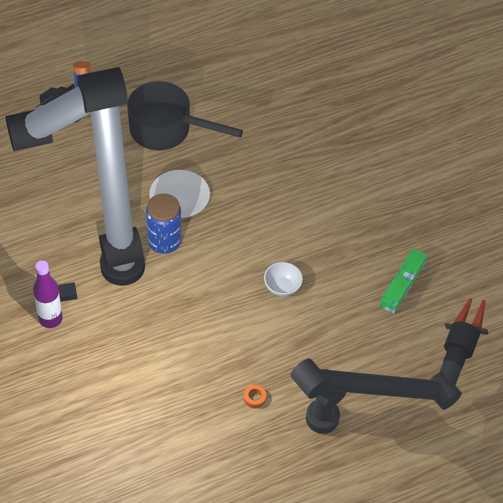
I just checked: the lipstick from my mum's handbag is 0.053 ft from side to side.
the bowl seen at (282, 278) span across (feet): 0.3
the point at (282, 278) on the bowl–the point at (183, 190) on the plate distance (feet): 1.3
